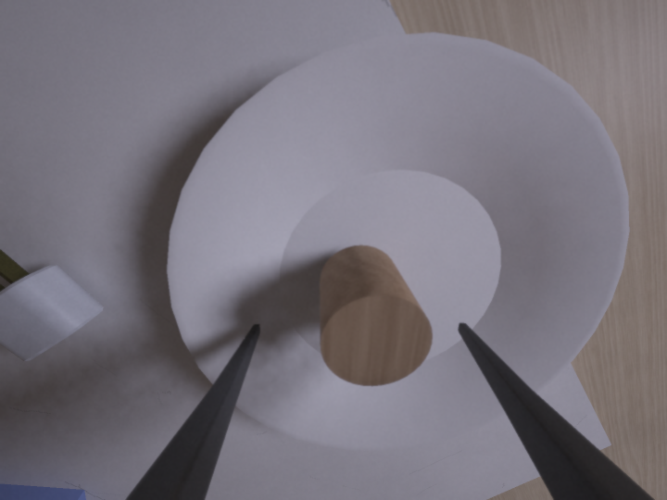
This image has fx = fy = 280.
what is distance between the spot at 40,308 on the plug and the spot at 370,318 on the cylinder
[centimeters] around 11.8 cm
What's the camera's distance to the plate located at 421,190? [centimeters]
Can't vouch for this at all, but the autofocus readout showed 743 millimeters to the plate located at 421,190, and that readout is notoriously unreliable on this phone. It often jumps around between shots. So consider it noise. around 10.4 cm
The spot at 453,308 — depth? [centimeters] around 12.5 cm
